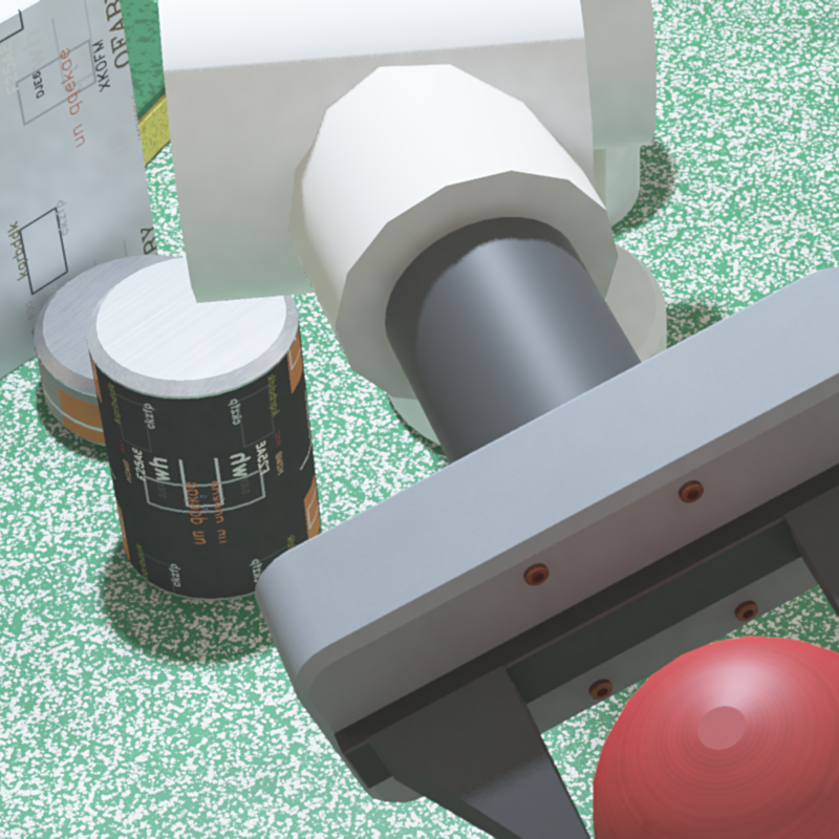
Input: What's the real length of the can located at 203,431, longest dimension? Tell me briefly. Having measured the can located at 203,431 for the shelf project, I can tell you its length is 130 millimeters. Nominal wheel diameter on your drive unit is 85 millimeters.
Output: From what you told me, 130 millimeters.
